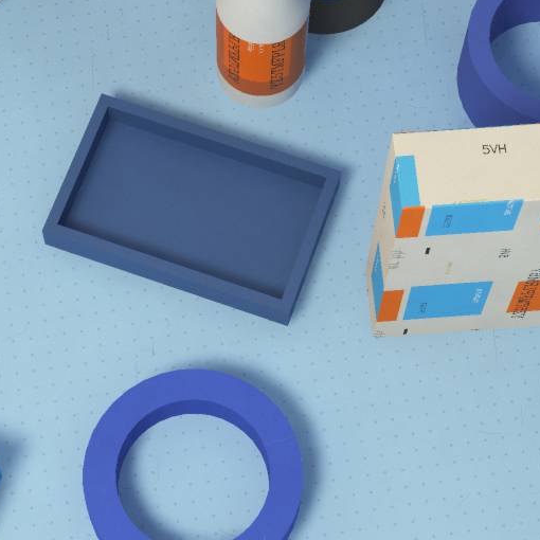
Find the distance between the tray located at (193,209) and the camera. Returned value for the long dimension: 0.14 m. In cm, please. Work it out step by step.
Physical size = 14.0 cm (given)
Edges: (70, 166), (316, 249)
Size in pixels = √((316 − 70)² + (249 − 166)²) = 260 px
Focal length ≈ 1820 px
Distance from the camera = focal length × physical size / size in pixels = 1820 × 14.0 / 260 = 98.0 cm
